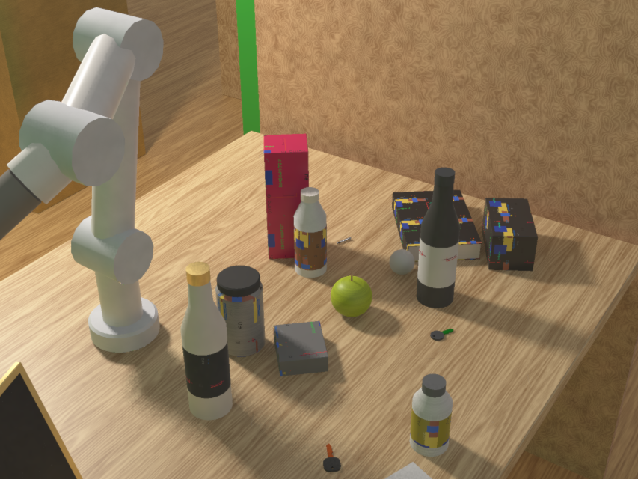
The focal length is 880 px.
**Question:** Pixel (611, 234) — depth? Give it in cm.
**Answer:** 163.3

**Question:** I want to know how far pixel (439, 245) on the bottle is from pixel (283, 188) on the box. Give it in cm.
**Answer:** 28.2

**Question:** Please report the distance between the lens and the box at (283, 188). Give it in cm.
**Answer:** 145.6

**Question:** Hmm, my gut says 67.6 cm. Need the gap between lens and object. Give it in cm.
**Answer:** 145.6

